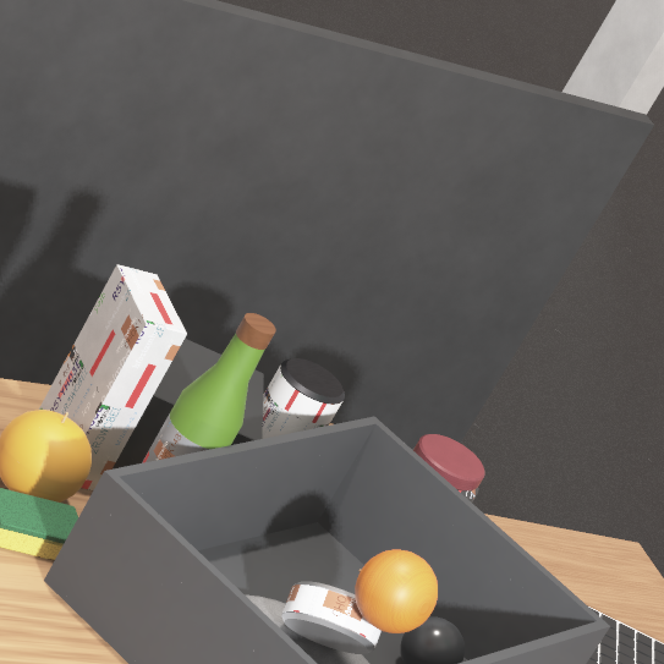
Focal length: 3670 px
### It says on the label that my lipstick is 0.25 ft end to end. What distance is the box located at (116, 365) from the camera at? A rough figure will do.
11 ft

